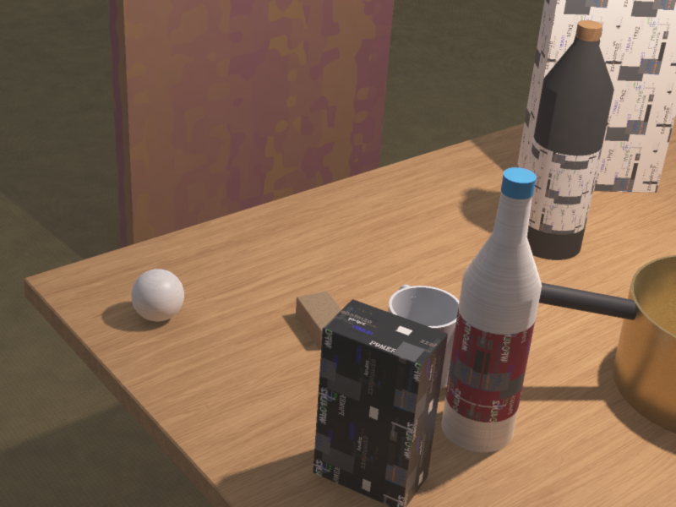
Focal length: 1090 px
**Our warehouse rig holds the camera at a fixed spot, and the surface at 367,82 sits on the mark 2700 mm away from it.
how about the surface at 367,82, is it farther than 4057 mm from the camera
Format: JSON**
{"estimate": false}

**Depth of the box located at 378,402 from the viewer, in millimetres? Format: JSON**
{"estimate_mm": 1056}

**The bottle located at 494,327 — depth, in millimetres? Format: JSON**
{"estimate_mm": 1105}

